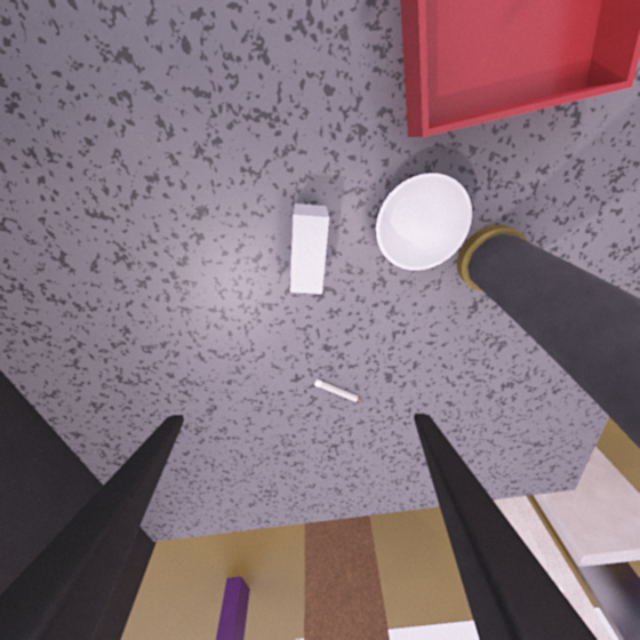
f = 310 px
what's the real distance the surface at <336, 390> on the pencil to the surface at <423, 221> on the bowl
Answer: 30.4 centimetres
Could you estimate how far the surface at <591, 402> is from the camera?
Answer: 59.2 centimetres
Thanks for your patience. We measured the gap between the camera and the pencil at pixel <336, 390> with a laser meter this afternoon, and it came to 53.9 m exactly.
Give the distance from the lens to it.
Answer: 53.9 m can't be right. It looks like about 53.9 centimetres.
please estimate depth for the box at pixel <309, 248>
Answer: 35.2 centimetres
